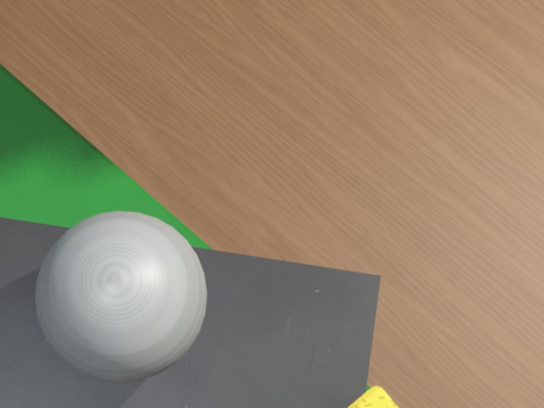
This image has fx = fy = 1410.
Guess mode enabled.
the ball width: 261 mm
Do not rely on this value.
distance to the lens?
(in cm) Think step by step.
Real size ≈ 6.5 cm
Endpoints: (61, 357), (182, 236)
Size in the image = √((182 − 61)² + (357 − 236)²) = 171 px
Distance from the camera = focal length × real size ÷ size in the image = 1410 × 6.5 ÷ 171 = 53.6 cm
